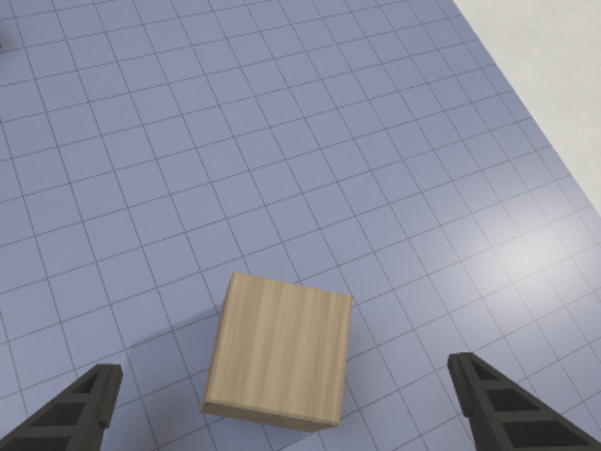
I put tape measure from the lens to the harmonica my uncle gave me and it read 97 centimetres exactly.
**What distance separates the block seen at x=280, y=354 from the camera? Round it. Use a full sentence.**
The camera sees the block seen at x=280, y=354 at a depth of 16 centimetres.

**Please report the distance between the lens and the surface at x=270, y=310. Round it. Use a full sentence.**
Relative to the camera, the surface at x=270, y=310 sits at a depth of 16 centimetres.

